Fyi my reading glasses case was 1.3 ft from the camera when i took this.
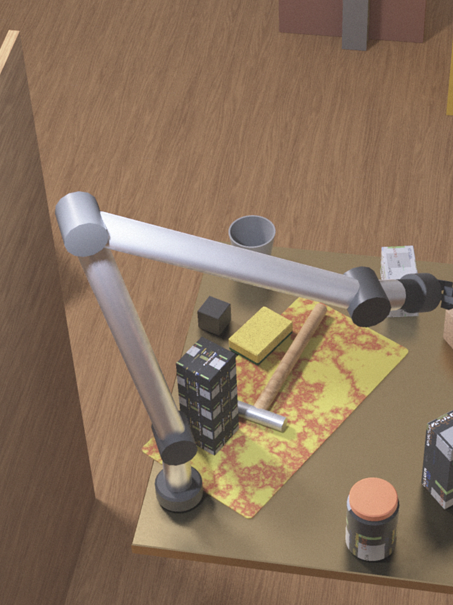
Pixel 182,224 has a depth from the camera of 14.5 ft.
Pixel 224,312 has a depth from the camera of 9.2 ft.
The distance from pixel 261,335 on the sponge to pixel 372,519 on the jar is 1.7 ft.
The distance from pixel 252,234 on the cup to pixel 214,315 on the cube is 0.7 ft.
